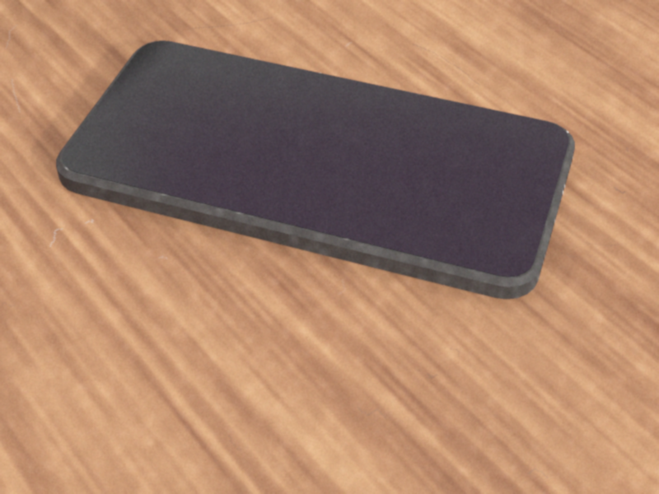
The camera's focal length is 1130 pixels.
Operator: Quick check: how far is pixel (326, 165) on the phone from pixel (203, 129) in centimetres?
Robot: Estimated: 3.9 cm.
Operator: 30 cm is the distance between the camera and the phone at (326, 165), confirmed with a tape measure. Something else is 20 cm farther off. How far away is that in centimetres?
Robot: That would be 50 cm.
